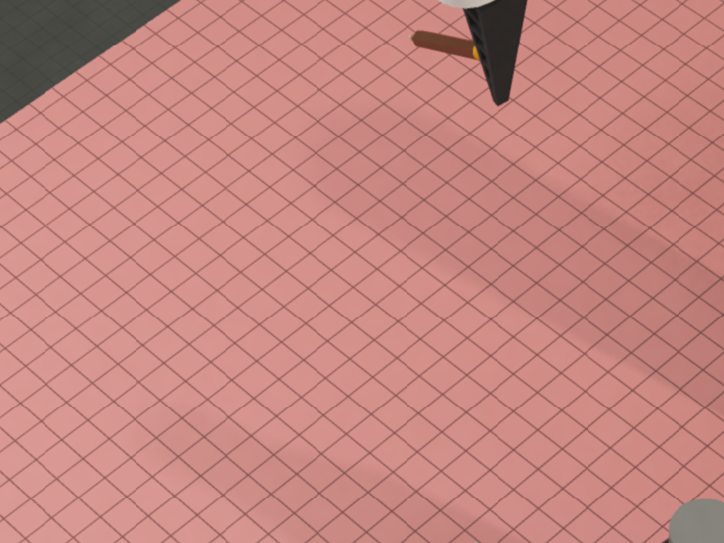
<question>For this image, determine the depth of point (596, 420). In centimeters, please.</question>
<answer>127.2 cm</answer>
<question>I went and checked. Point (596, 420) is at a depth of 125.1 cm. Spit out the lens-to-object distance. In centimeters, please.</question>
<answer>125.1 cm</answer>
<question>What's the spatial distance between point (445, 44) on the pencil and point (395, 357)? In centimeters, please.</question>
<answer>16.8 cm</answer>
